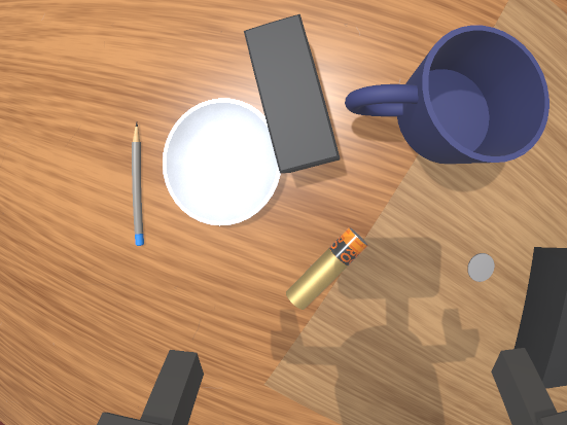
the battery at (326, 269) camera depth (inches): 9
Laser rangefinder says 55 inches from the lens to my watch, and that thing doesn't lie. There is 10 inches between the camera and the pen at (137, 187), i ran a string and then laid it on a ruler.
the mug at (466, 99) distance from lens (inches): 8
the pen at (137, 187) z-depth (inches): 10
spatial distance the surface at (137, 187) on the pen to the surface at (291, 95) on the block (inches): 6
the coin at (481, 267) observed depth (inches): 9
